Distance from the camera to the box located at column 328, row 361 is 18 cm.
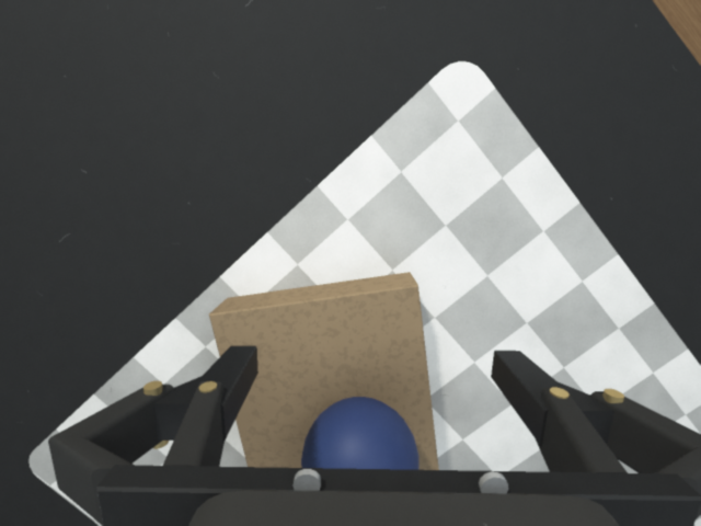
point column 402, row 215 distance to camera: 19.1 cm
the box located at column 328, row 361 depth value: 18 cm
